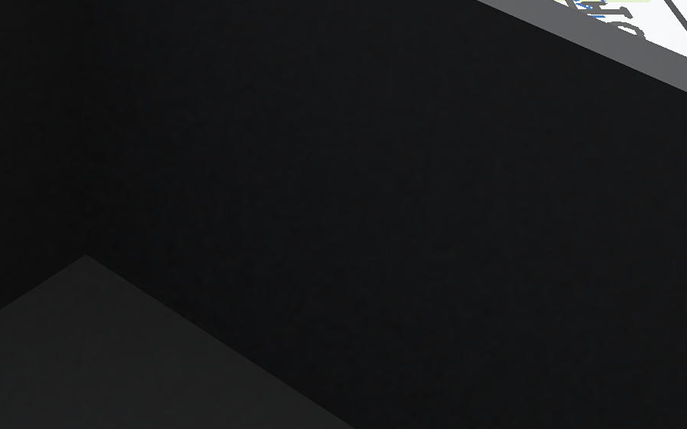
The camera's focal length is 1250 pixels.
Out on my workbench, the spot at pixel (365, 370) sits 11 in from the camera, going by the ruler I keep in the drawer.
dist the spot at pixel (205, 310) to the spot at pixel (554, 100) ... 4.8 in
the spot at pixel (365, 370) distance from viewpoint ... 11 in
